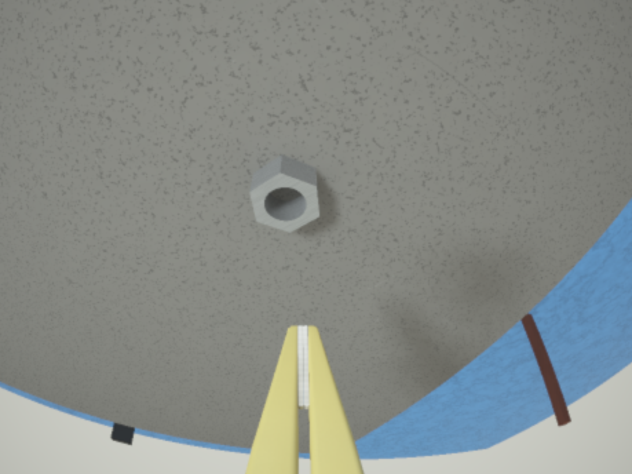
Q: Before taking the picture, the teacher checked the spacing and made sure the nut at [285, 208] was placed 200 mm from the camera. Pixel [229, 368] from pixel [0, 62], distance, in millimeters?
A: 344 mm
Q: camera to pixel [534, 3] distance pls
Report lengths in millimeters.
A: That's 124 mm.
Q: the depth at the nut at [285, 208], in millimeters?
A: It's 200 mm, as stated.
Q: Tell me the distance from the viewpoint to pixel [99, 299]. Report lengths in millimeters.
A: 273 mm.
